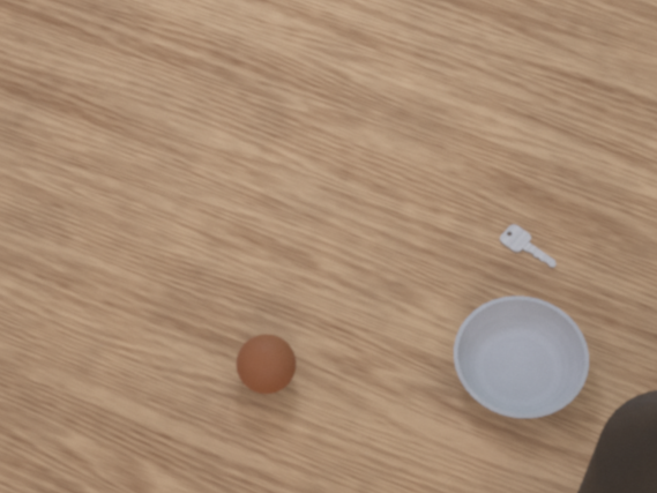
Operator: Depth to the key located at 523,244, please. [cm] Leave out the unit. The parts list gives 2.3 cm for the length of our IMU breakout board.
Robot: 112.1
